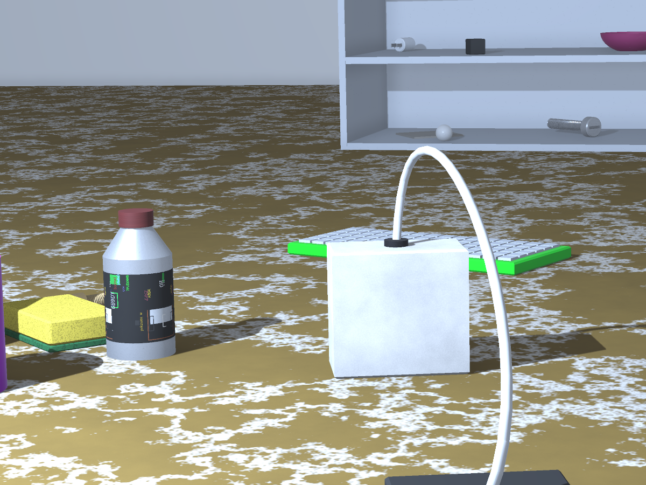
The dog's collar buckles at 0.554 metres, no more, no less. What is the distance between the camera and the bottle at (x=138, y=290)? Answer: 1.431 metres
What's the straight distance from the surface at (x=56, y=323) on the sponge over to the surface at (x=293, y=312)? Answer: 0.258 metres
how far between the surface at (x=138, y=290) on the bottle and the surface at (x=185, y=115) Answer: 2.661 metres
